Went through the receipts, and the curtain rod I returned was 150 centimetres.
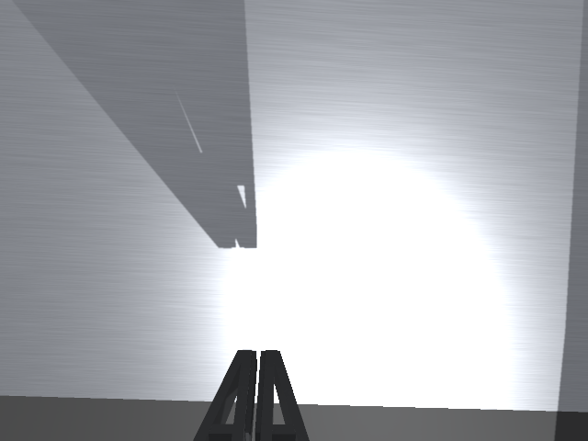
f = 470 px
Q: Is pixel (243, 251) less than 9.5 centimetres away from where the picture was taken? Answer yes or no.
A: no
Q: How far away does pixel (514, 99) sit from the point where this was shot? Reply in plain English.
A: I'd say 10.7 centimetres.
